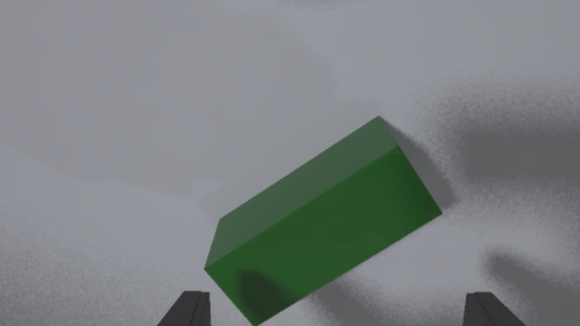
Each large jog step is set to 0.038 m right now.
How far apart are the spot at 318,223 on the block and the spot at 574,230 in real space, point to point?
~0.107 m
